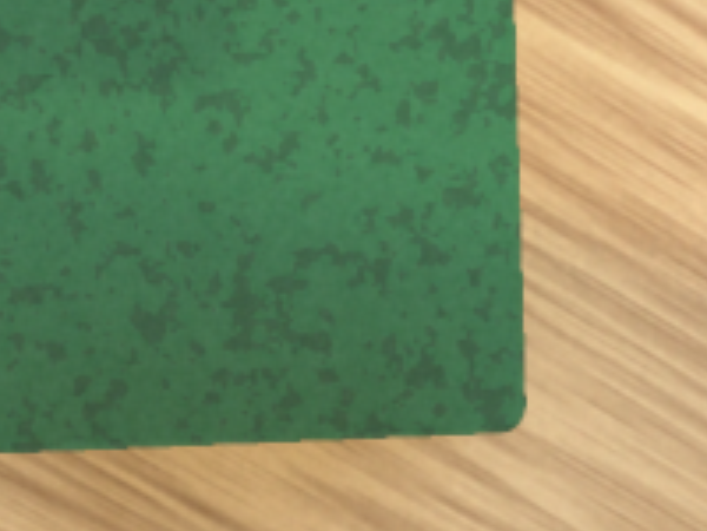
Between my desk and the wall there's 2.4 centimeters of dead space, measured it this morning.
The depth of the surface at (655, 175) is 17.1 centimeters.
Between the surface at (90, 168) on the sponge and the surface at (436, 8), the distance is 4.4 centimeters.
